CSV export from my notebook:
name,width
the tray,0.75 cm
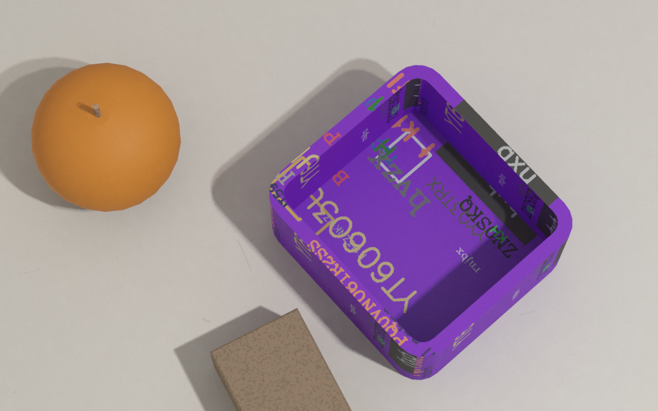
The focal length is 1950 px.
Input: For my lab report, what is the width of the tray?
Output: I think there's been a mix-up: it looks like 10 cm, not 0.75 cm.
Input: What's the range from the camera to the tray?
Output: 85.2 cm
